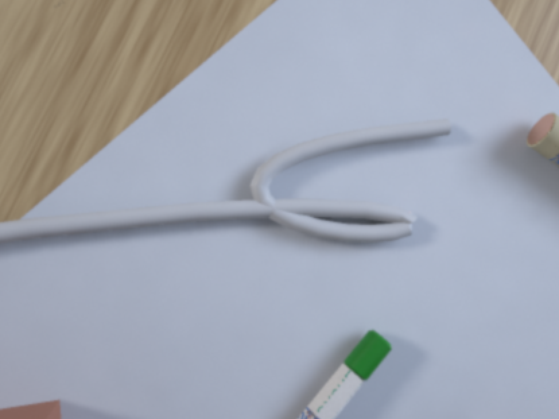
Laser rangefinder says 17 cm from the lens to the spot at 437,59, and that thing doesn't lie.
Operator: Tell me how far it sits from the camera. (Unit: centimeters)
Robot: 17 cm
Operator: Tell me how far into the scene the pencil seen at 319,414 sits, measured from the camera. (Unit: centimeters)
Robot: 15.4 cm
